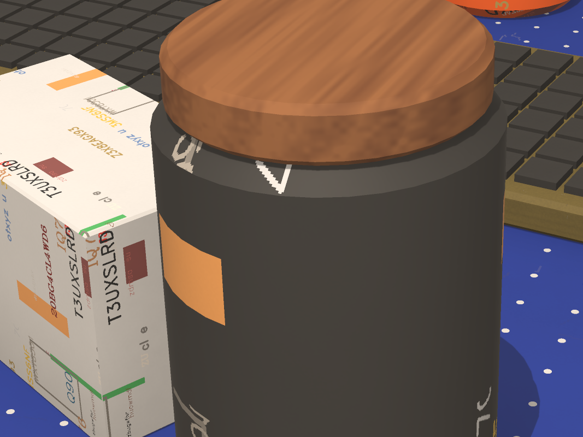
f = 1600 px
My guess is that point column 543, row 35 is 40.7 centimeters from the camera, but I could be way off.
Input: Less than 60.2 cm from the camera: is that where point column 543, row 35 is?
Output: nope
